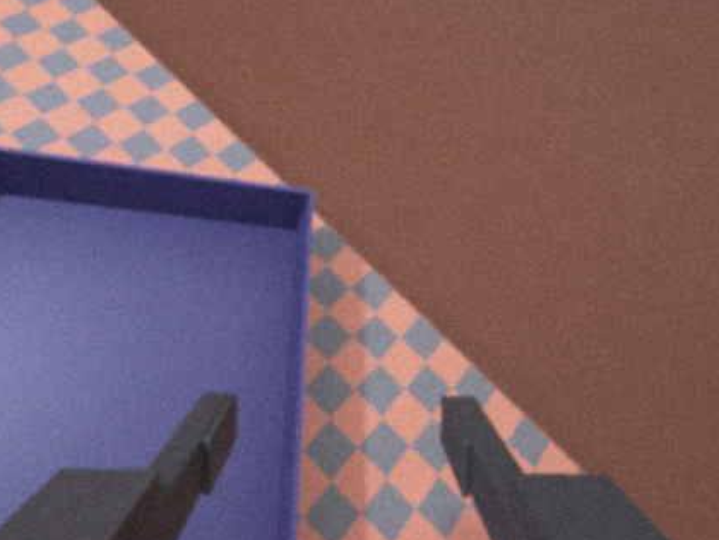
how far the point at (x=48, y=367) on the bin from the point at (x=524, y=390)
1095 mm
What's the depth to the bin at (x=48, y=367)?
266 mm
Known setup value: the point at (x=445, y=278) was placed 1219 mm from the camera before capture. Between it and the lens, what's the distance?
1219 mm
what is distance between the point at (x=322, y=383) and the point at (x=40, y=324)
162 mm
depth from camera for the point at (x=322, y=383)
302 mm
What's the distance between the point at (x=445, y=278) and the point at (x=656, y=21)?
1687 mm
